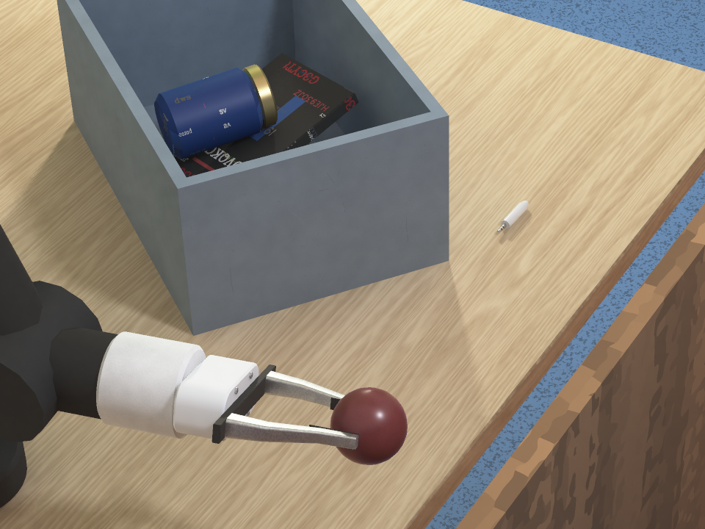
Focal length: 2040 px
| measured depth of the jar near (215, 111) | 1.93 metres |
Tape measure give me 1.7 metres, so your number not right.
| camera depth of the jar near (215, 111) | 1.7 metres |
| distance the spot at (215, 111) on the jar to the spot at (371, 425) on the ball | 0.48 metres |
